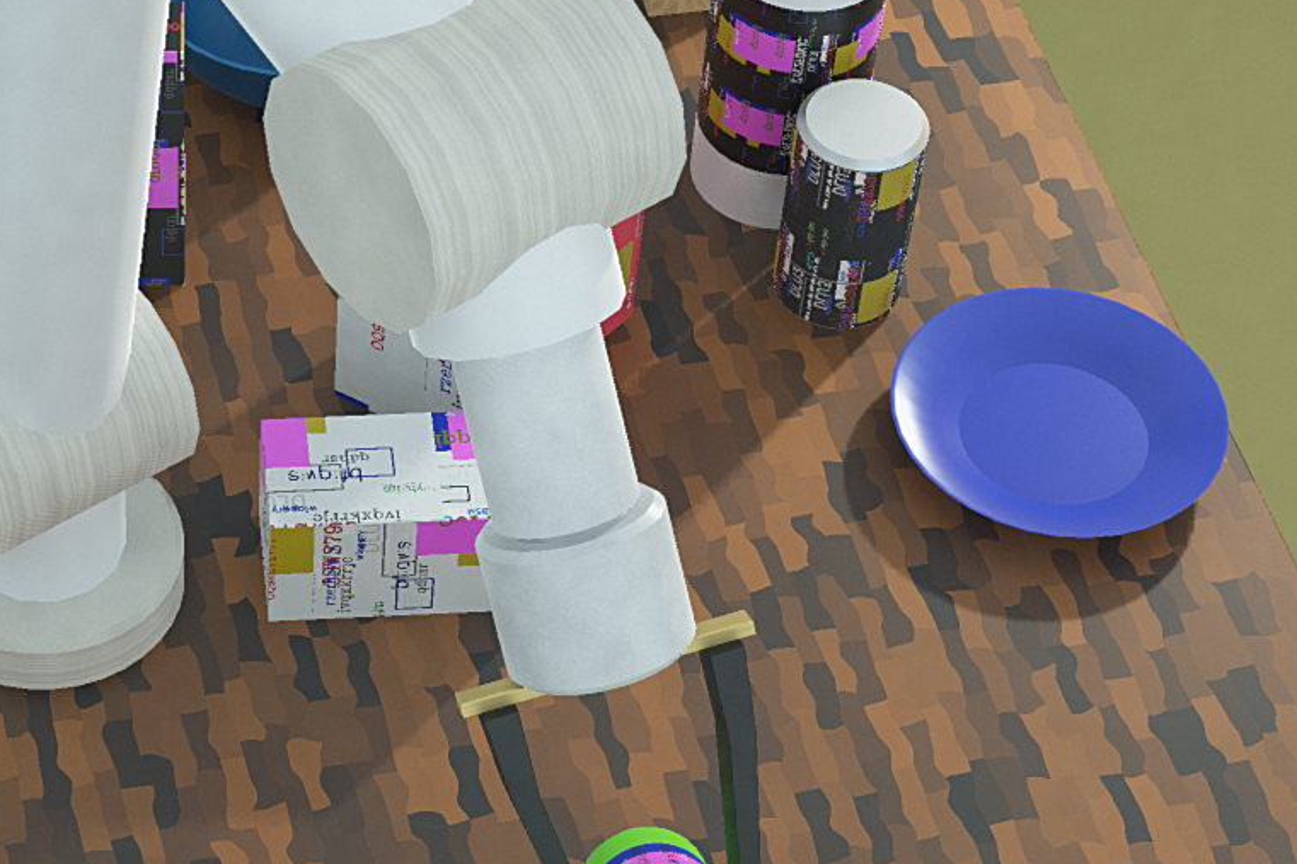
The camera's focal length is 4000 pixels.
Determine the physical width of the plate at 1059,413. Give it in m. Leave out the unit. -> 0.17
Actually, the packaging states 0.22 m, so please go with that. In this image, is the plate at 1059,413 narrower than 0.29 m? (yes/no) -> Yes.
